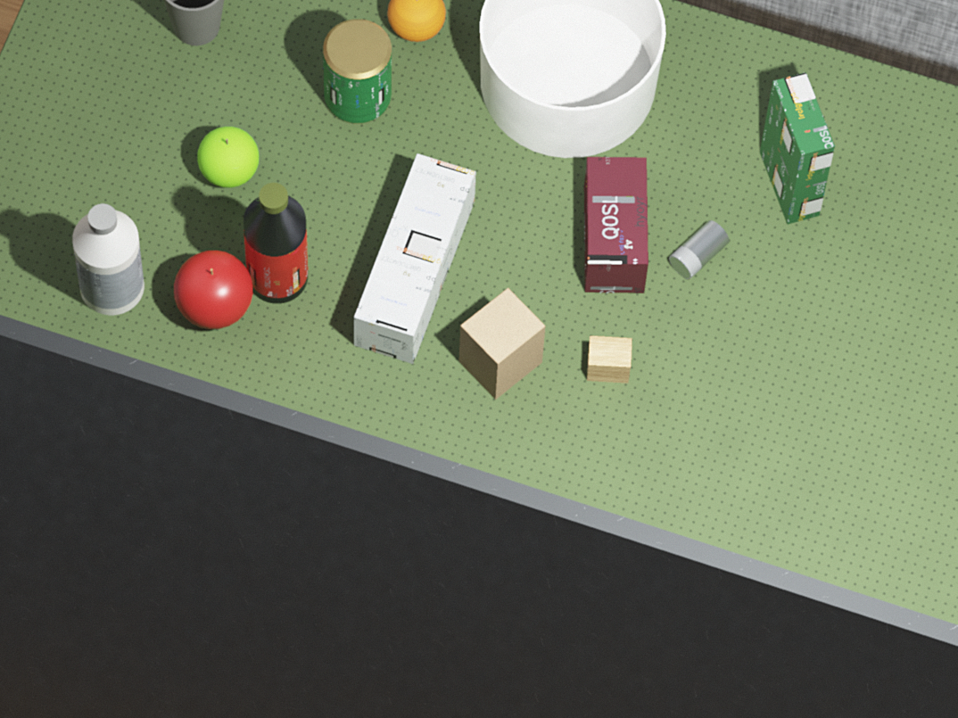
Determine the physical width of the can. 0.07 meters
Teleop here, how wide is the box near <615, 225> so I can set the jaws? 0.07 meters
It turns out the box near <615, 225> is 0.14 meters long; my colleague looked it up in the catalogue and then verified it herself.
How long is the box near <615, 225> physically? 0.14 meters
